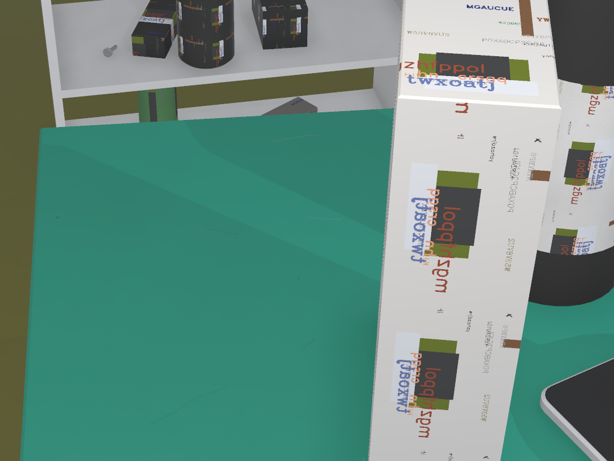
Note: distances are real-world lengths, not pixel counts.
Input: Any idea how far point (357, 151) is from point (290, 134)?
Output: 0.052 m
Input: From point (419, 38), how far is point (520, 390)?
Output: 0.311 m
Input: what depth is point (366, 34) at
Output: 1.97 m
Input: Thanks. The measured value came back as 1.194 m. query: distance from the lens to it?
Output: 1.194 m
